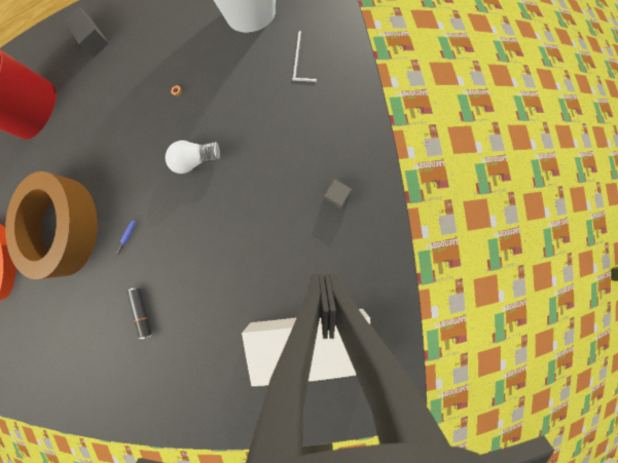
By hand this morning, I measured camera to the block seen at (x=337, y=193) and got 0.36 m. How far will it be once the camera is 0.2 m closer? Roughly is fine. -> 0.16 m
